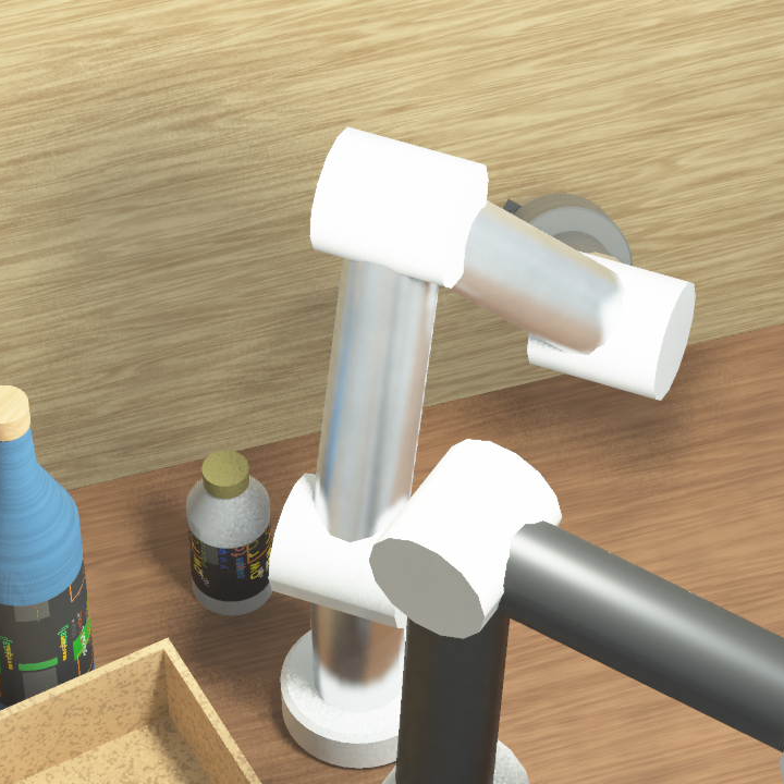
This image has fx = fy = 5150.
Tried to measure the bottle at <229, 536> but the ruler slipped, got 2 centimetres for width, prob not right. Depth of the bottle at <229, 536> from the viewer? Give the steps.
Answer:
Real size ~ 5.3 cm
Opposite edges: (189, 535), (270, 529)
Size in pixels = sqrt((270 - 189)**2 + (535 - 529)**2) = 81 px
Depth = focal length * real size / size in pixels = 5150 * 5.3 / 81 = 337.0 cm
